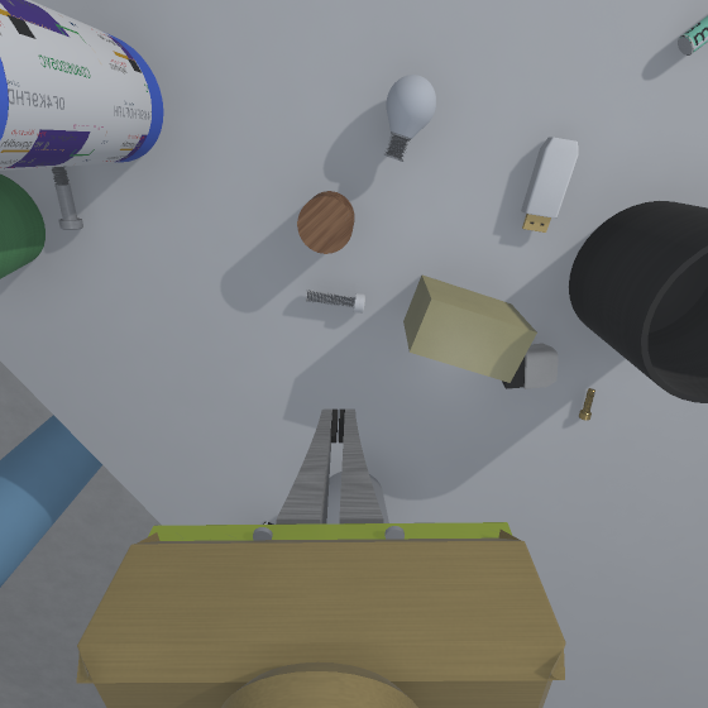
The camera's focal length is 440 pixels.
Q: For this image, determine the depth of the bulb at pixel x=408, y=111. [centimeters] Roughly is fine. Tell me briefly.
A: 22 centimetres, roughly.
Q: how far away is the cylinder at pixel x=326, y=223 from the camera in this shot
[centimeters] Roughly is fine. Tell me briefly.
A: I'd say 24 centimetres.
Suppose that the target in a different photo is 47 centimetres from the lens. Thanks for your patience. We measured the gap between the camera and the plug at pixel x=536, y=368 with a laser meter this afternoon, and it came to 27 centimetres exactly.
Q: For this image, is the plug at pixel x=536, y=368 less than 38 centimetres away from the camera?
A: yes
